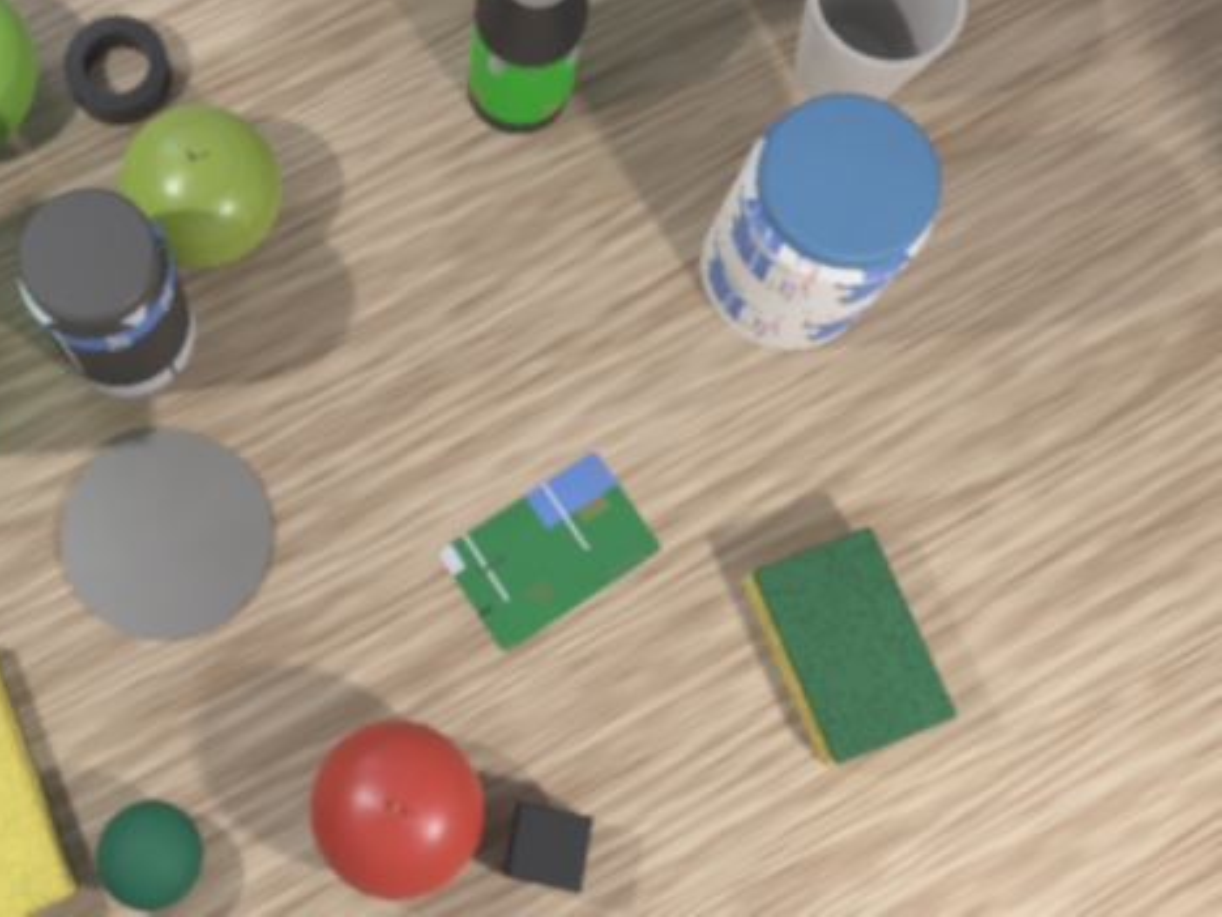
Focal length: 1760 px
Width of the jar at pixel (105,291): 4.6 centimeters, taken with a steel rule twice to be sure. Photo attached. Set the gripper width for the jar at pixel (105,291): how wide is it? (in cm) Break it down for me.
True size = 4.6 cm (from the question)
So the width is 4.6 cm.
